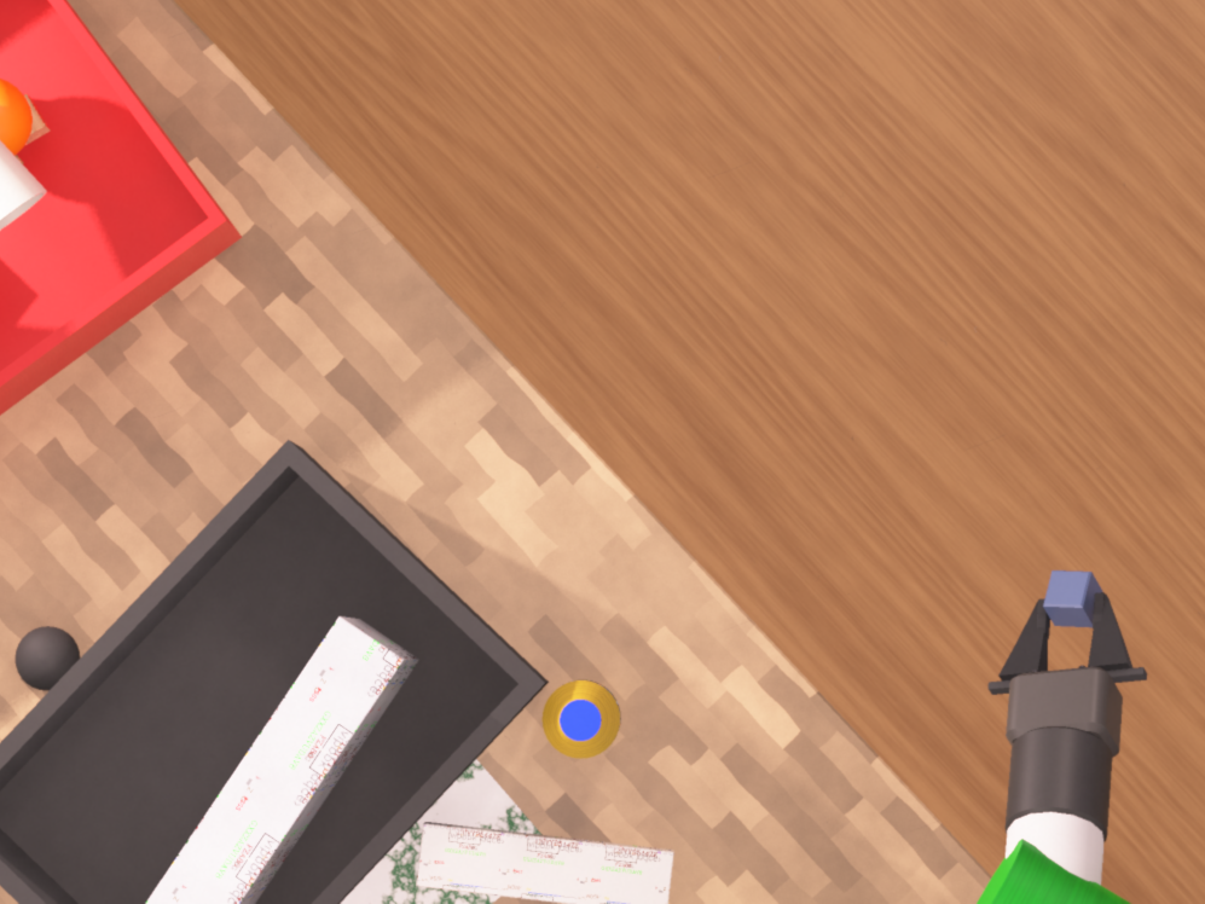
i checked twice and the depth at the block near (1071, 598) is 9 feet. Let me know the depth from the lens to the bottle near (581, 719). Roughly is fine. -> 9 feet
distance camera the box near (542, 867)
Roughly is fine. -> 10 feet
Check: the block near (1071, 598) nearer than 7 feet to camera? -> no
